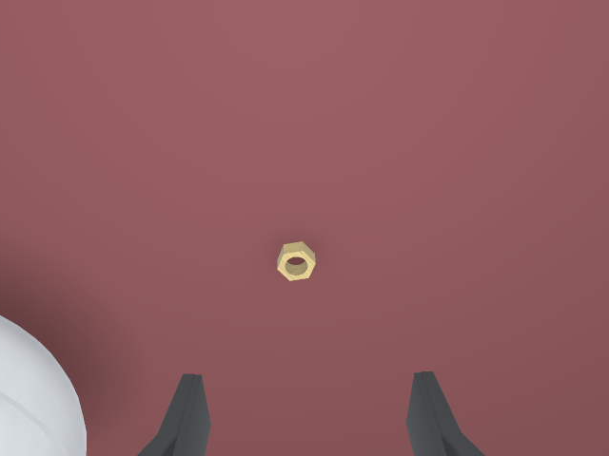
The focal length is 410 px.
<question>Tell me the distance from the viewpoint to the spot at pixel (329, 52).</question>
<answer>I'd say 15.6 centimeters.</answer>
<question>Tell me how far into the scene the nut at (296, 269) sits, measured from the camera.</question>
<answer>The nut at (296, 269) sits about 20.3 centimeters away.</answer>
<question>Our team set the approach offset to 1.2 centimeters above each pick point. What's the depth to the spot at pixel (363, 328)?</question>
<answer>It's about 22.9 centimeters away.</answer>
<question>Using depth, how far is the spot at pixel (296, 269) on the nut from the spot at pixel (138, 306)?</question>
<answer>About 8.7 centimeters, straight-line.</answer>
